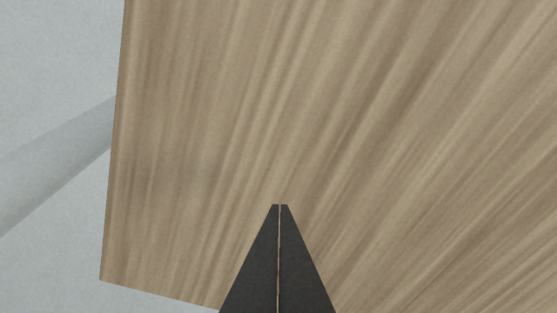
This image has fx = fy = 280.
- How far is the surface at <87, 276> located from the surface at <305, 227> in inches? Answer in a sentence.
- It's about 76.4 inches.
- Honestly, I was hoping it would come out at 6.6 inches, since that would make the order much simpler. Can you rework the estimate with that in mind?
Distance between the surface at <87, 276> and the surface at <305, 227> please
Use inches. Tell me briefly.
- 76.4 inches
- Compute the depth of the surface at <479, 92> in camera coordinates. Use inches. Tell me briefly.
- Somewhere near 4.5 inches.
